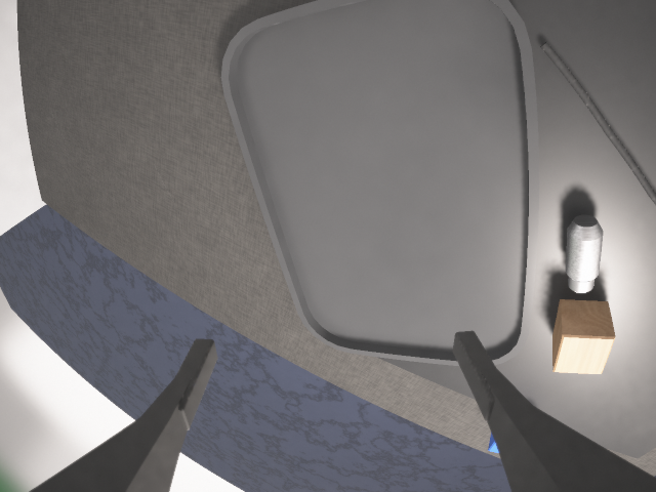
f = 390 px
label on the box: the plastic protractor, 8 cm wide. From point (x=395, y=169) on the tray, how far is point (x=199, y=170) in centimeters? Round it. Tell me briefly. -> From point (x=395, y=169) on the tray to point (x=199, y=170) it is 17 cm.
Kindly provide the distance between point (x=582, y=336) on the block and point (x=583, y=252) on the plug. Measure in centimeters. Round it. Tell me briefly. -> From point (x=582, y=336) on the block to point (x=583, y=252) on the plug it is 6 cm.
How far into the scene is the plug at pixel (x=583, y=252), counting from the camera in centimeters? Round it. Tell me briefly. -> The camera is separated from the plug at pixel (x=583, y=252) by 20 cm.
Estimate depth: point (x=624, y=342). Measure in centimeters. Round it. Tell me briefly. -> Point (x=624, y=342) sits 24 cm from the camera.
